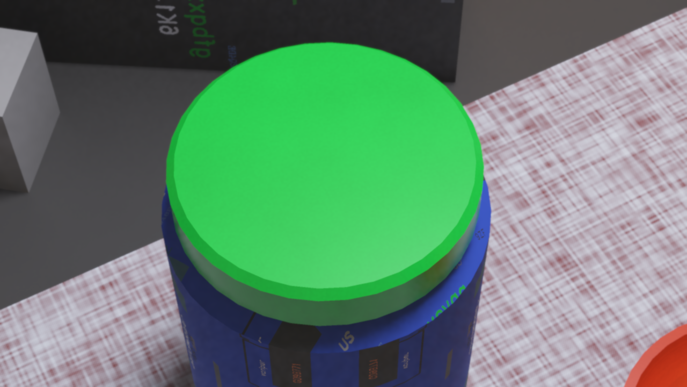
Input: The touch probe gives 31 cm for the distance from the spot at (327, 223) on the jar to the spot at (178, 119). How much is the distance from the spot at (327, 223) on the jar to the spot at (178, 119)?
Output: 31 cm.
